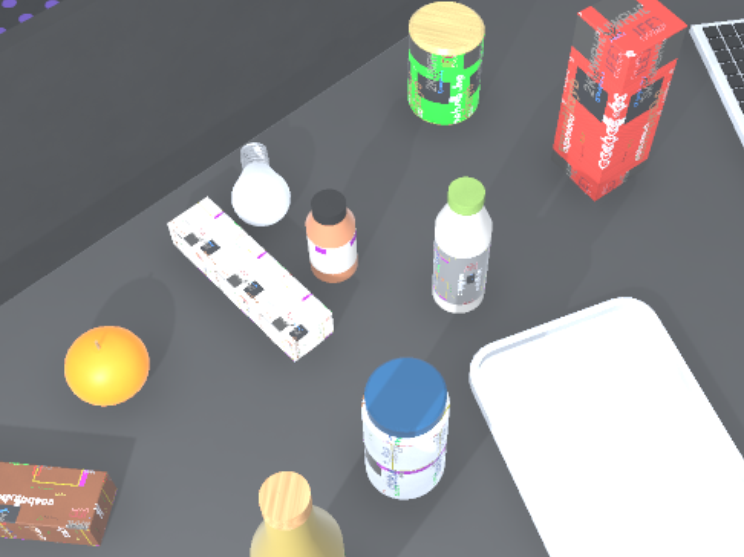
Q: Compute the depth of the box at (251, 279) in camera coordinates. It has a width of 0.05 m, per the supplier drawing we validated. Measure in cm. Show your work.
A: True span ≈ 5.0 cm (from the question)
Opposite edges: (229, 298), (270, 257)
Apparent span = √((270 − 229)² + (298 − 257)²) = 58 px
Focal length ≈ 1060 px
Depth = focal length × true span / apparent span = 1060 × 5.0 / 58 = 91.4 cm
